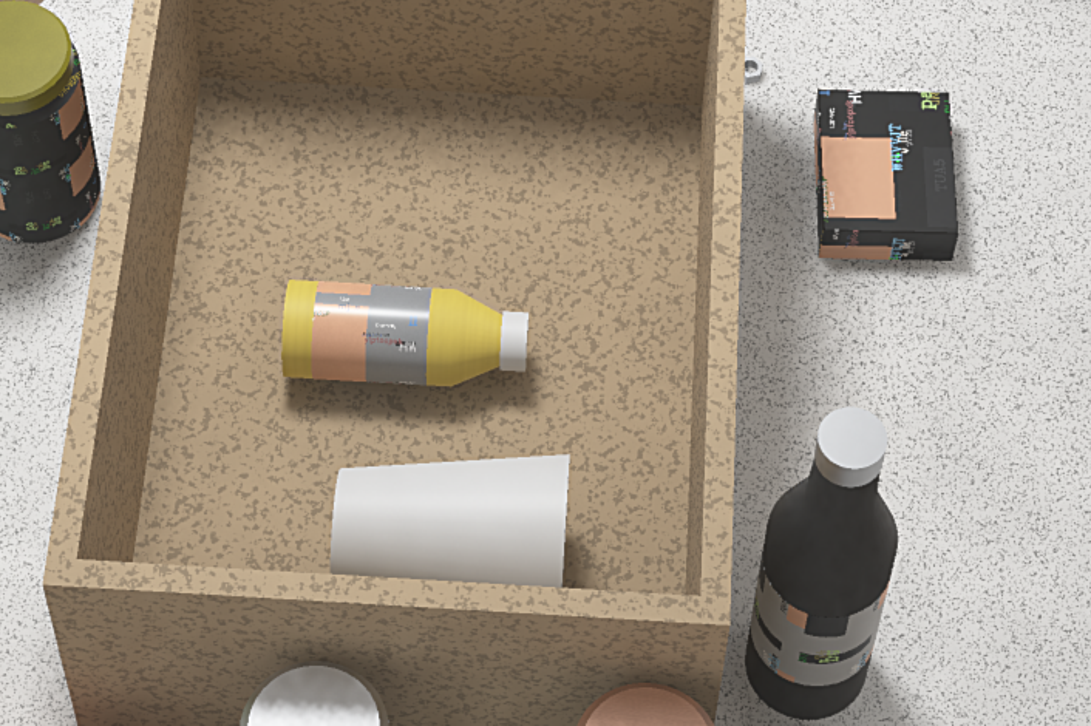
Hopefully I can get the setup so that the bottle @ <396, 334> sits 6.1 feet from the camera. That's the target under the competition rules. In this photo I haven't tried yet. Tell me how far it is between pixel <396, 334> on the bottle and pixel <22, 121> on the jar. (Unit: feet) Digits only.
0.7

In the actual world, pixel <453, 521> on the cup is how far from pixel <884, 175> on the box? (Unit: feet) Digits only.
1.1

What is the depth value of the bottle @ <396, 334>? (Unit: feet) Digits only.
5.3

